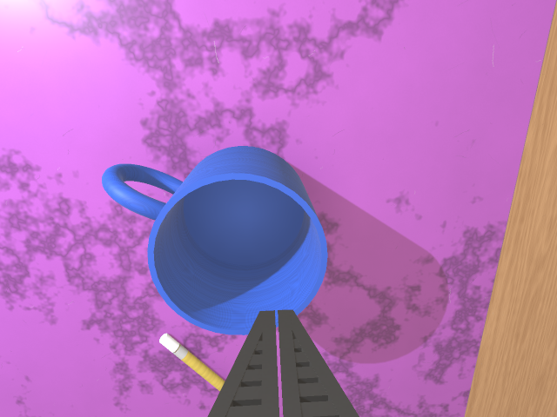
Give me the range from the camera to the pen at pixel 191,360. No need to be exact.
Approx. 28 cm
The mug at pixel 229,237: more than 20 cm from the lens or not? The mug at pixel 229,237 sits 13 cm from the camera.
No
